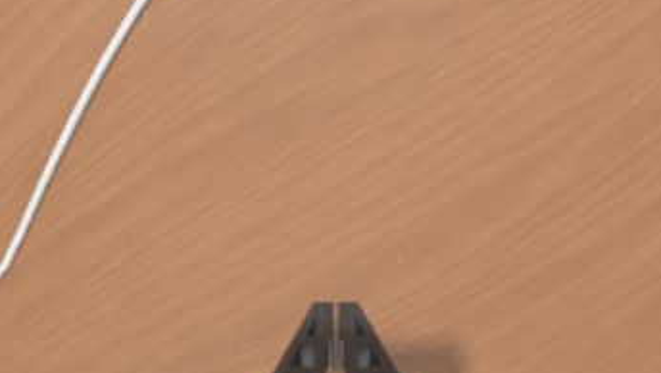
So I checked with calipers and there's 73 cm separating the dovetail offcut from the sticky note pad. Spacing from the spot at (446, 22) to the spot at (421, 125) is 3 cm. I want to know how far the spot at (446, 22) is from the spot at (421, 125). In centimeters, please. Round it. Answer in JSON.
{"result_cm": 3}
